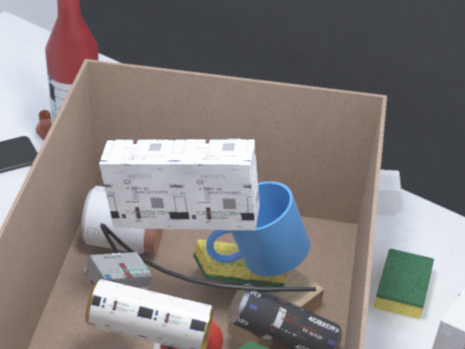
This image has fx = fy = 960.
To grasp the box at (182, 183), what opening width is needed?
~10.8 cm
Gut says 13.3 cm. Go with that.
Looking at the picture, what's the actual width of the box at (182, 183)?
~10.8 cm
